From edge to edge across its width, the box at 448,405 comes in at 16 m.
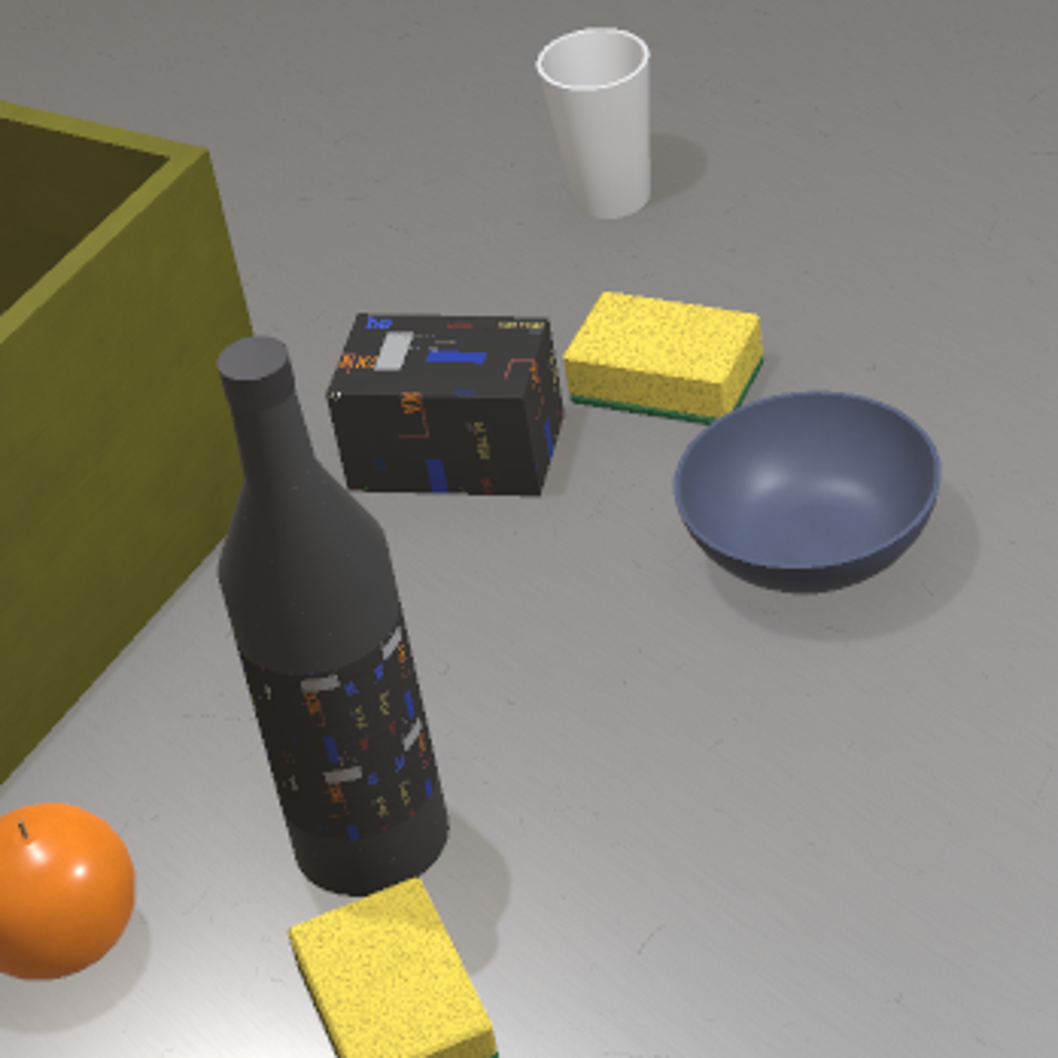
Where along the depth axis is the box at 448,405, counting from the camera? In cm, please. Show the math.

16 m can't be right, so I'll go by the picture.
Real size: about 12.9 cm
Edge pixels: (329, 402), (560, 407)
Size in pixels = sqrt((560 - 329)^2 + (407 - 402)^2) = 231 px
Focal length: about 2860 px
Depth = focal length * real size / size in pixels = 2860 * 12.9 / 231 = 159.7 cm
